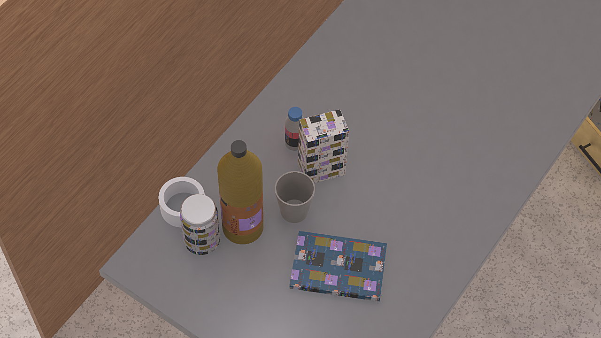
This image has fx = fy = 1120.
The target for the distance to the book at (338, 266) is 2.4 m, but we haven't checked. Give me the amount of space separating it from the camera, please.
2.32 m from the camera.
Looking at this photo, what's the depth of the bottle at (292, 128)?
Close to 2.42 m.
